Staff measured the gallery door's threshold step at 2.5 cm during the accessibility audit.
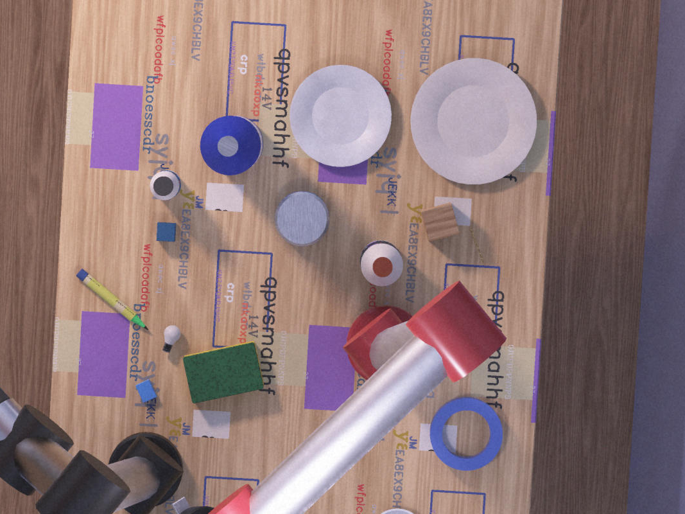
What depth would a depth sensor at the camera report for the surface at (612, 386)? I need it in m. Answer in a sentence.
The distance from the camera to the surface at (612, 386) is 5.28 meters.
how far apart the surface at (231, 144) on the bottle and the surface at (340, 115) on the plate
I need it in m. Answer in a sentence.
The vector from the surface at (231, 144) on the bottle to the surface at (340, 115) on the plate has a length of 0.35 meters.
